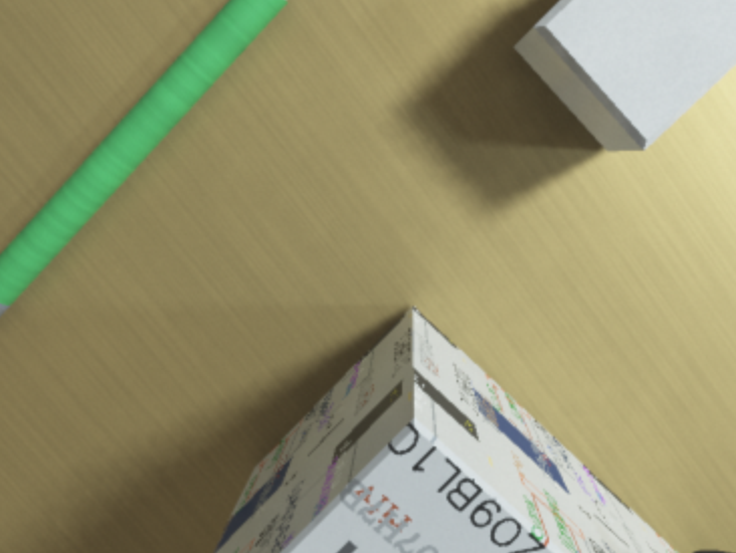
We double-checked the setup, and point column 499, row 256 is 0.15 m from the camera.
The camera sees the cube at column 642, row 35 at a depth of 0.118 m.
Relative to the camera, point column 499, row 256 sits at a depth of 0.15 m.
